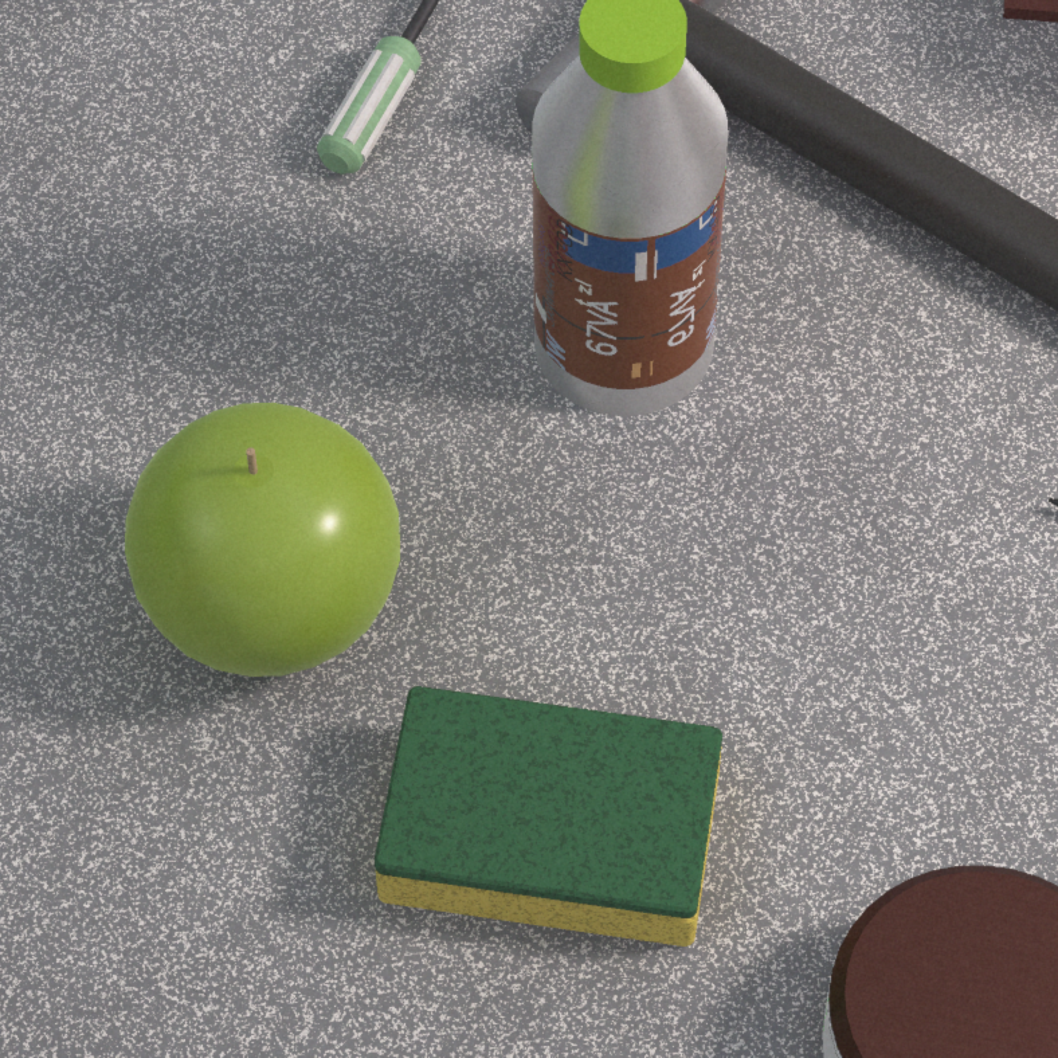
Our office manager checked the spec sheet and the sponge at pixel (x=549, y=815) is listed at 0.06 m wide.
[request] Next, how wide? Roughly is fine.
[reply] From what you told me, 0.06 m.
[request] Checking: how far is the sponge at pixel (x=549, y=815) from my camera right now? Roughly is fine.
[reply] That's 0.91 m.
